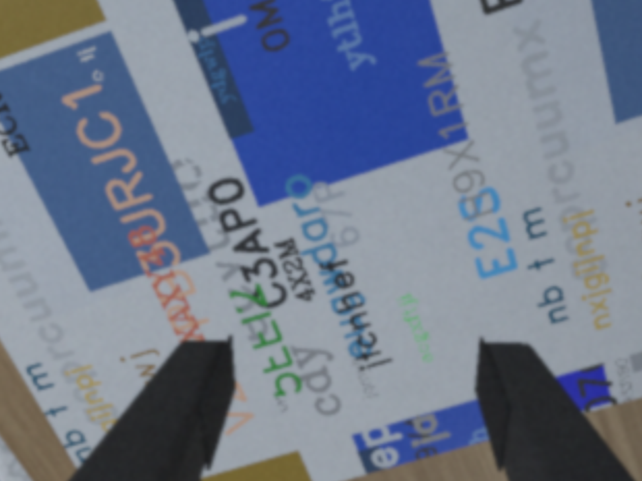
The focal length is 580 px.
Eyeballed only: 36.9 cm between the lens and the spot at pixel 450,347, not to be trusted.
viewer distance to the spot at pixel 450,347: 21.8 cm
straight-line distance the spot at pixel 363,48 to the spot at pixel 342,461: 16.1 cm
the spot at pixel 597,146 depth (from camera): 18.7 cm
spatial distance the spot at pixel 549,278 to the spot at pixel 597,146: 5 cm
